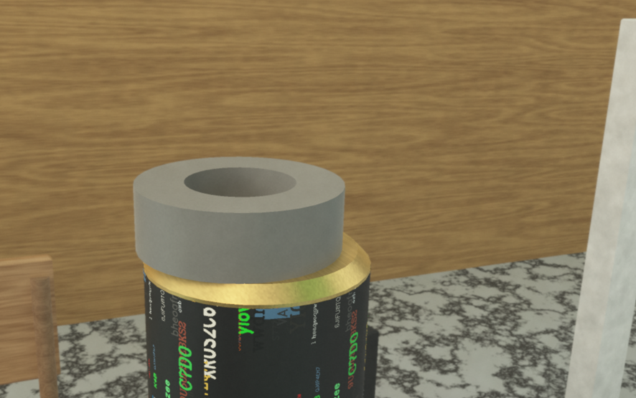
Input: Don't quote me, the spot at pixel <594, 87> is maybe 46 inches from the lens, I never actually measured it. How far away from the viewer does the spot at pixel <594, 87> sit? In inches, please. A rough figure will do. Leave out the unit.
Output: 138
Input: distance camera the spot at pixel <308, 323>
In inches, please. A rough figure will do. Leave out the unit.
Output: 8
